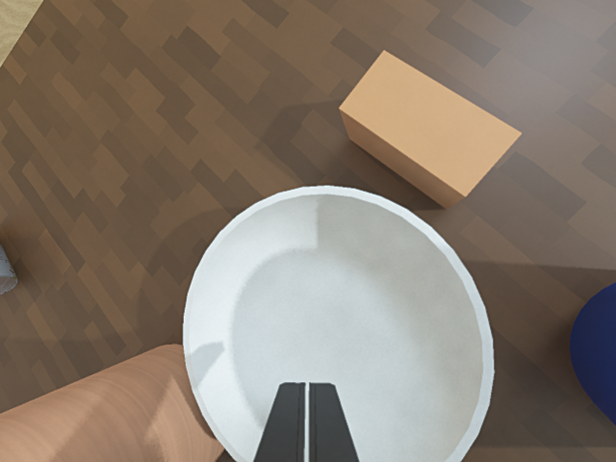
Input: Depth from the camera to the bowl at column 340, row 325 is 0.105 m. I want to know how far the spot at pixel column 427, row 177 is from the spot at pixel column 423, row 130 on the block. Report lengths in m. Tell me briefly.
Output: It comes to 0.014 m.
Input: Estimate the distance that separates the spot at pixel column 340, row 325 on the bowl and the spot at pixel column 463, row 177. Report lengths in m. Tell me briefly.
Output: I get 0.064 m.
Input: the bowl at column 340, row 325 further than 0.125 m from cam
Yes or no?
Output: No
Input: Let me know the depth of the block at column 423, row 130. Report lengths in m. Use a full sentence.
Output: The camera is 0.08 m from the block at column 423, row 130.
